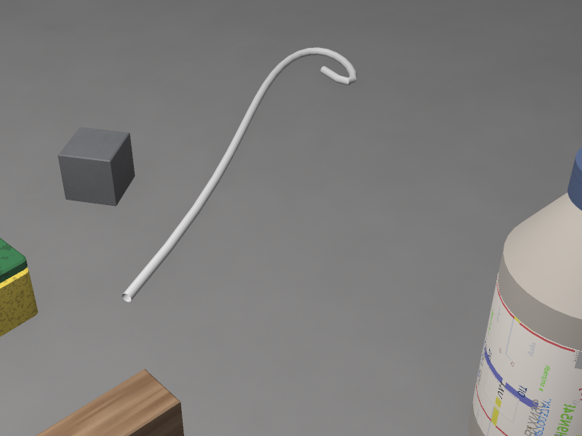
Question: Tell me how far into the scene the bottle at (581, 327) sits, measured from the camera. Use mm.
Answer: 293

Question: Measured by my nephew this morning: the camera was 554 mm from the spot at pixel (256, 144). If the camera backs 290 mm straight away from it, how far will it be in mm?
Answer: 844

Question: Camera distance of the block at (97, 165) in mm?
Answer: 484

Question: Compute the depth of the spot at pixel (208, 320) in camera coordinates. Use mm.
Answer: 424

